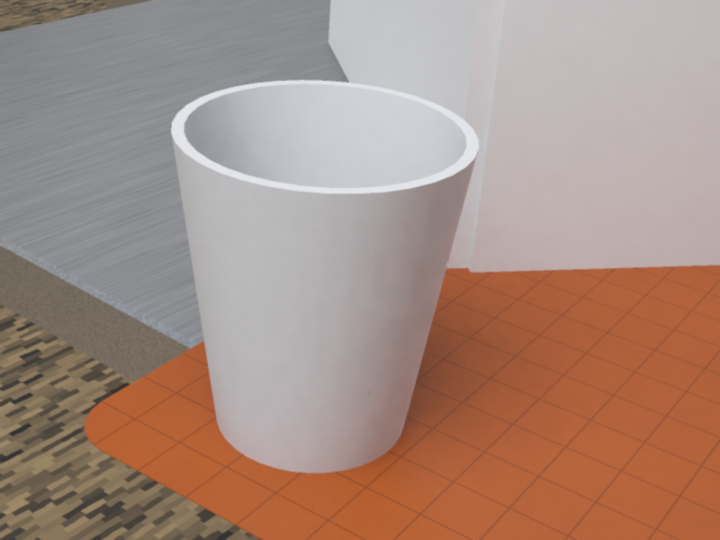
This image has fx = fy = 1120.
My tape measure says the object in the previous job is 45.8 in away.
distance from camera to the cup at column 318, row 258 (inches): 10.1
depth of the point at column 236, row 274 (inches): 10.5
